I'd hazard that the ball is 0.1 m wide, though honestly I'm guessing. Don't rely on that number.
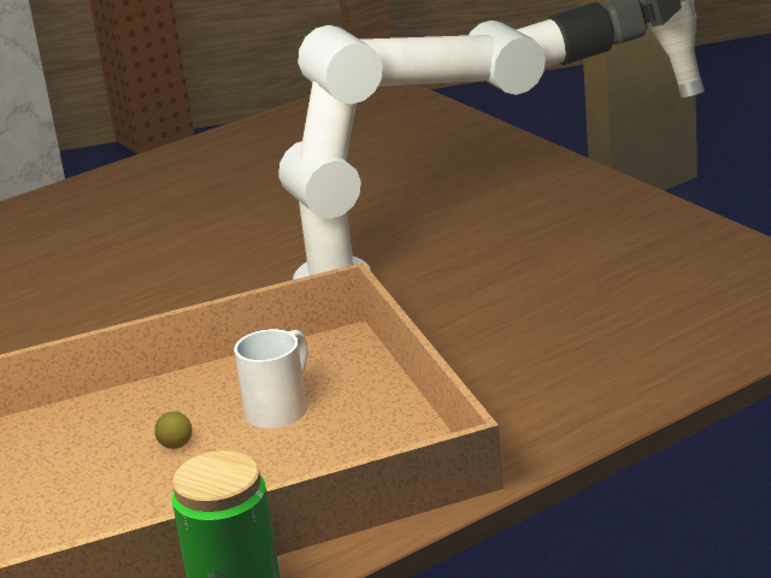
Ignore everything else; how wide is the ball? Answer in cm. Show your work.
Depth ≈ 185.6 cm
Endpoints: (154, 430), (190, 430)
Span in pixels = 190 - 154 = 36 px
Focal length ≈ 1760 px
Physical span = depth * span in pixels / focal length = 185.6 * 36 / 1760 = 3.8 cm
